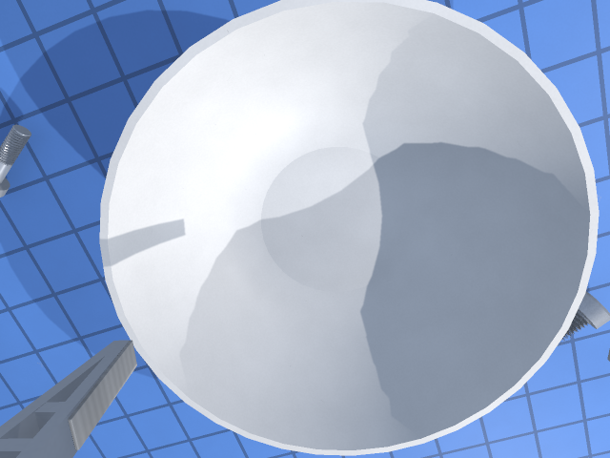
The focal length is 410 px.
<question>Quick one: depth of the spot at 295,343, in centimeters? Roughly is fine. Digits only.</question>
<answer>21</answer>
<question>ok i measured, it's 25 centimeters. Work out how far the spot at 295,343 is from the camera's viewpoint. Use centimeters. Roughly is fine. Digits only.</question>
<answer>25</answer>
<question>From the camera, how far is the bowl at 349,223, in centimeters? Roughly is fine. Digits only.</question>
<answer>24</answer>
